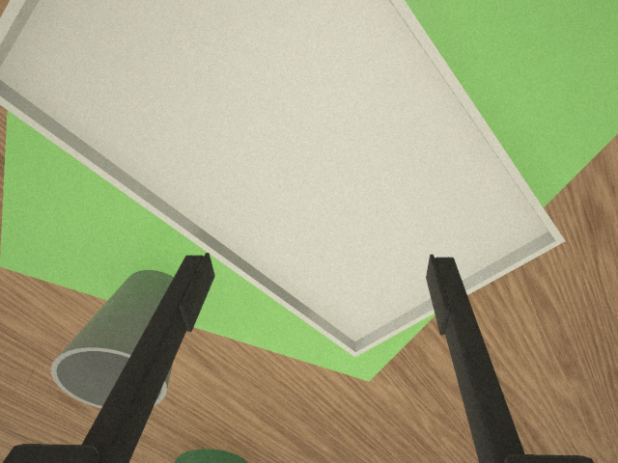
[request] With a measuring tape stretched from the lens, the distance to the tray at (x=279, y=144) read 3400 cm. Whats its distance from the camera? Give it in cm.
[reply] That 3400 cm doesn't fit this picture. I'd estimate 22.2 cm.
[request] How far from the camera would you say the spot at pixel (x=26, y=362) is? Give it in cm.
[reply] about 35.7 cm
